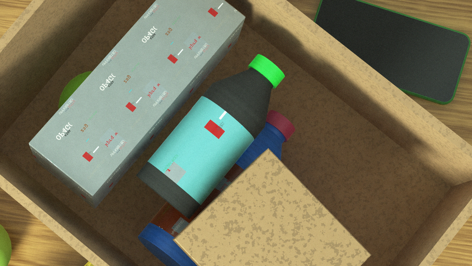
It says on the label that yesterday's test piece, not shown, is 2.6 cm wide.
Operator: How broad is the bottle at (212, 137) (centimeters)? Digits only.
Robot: 5.7
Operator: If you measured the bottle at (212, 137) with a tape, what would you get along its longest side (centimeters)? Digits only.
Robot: 14.6
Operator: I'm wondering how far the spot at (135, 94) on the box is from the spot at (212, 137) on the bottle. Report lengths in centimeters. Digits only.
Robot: 7.6
